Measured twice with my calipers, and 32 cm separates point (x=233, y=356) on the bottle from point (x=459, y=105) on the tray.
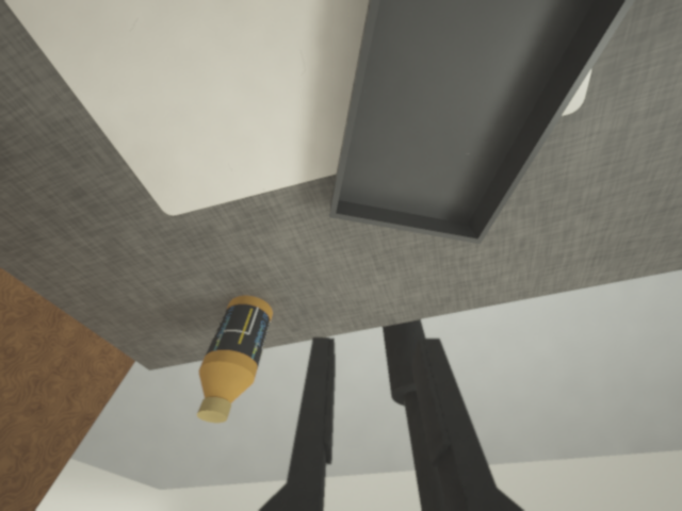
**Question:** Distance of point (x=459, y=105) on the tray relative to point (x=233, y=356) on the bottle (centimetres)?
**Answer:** It's 32 cm.

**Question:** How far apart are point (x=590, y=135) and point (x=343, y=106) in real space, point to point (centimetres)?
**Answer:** 21.4 cm

